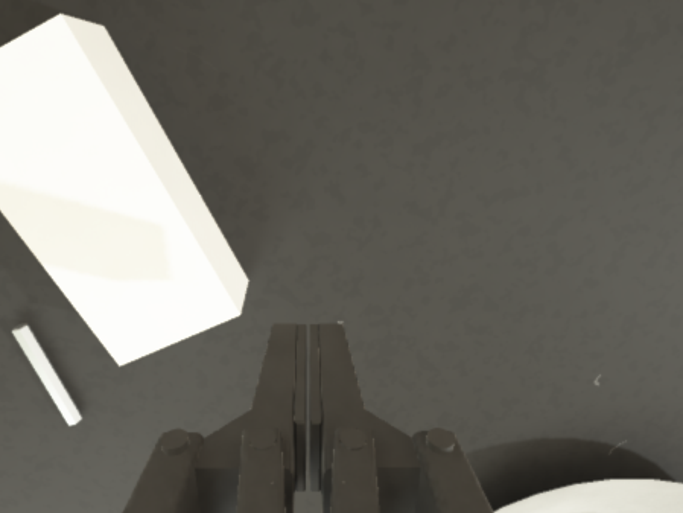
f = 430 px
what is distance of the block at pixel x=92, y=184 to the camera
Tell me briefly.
Around 12.8 cm.

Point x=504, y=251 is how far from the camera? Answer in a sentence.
Point x=504, y=251 sits about 18.3 cm away.

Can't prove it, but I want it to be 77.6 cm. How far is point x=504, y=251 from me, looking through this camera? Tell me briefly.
About 18.3 cm.

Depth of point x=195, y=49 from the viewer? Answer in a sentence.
The camera is 14.2 cm from point x=195, y=49.

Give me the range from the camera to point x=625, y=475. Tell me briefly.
About 24 cm from the camera.

